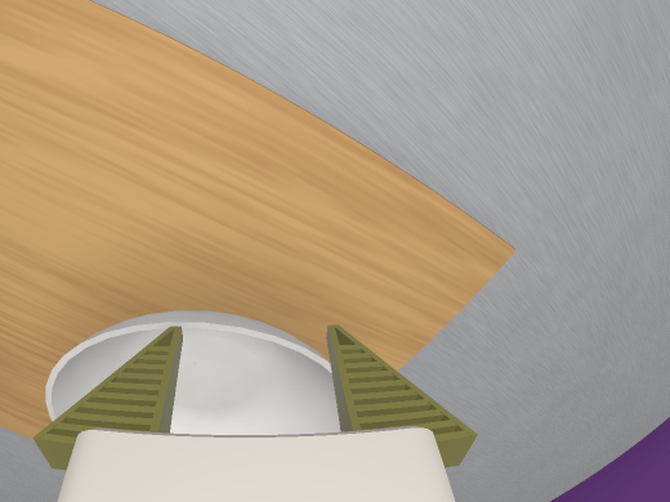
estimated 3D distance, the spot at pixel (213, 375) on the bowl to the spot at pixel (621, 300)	26.9 cm
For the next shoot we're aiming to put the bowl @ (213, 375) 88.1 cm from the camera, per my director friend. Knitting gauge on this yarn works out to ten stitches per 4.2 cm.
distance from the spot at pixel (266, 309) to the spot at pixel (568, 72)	17.6 cm
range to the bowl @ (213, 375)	21.9 cm
